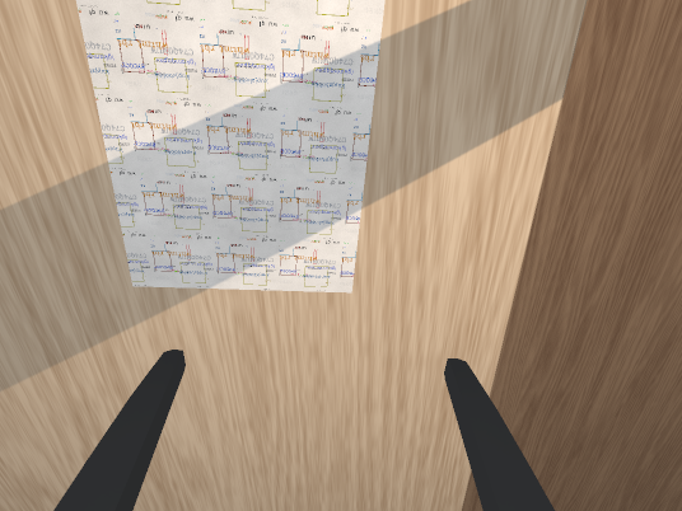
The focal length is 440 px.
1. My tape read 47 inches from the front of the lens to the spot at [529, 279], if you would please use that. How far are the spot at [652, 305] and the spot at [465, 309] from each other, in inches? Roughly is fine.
47 inches
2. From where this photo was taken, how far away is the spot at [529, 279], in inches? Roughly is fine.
47 inches
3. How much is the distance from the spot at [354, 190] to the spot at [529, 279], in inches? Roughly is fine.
40 inches
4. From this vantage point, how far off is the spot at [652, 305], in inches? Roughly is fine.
50 inches
